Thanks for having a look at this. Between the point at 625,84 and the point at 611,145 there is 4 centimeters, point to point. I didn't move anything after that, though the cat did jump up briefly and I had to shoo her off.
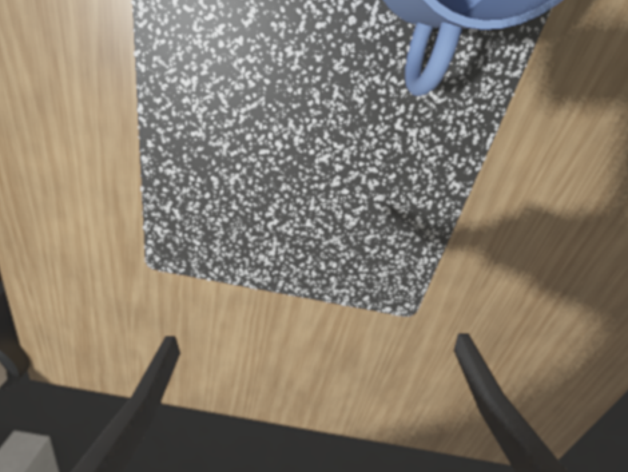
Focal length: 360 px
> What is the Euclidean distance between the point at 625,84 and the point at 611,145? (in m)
0.04 m.
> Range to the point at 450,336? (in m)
Approximately 0.351 m.
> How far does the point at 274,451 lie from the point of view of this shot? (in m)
Approximately 1.639 m.
